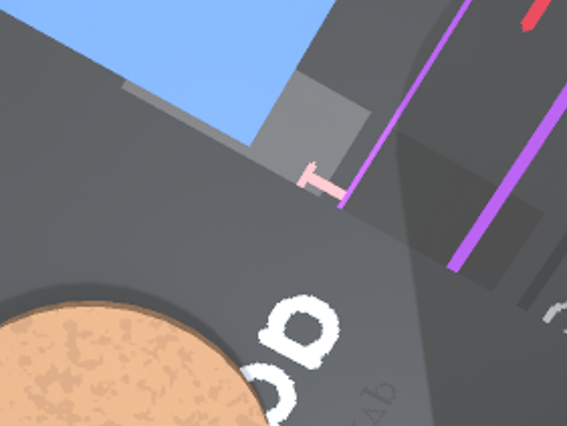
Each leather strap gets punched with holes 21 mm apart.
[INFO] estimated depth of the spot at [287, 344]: 287 mm
